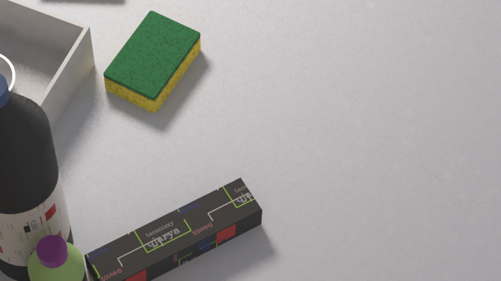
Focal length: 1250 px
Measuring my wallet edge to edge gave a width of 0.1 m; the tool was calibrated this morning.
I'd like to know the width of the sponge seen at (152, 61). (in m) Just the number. 0.08
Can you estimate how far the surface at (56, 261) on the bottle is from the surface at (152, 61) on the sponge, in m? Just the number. 0.32
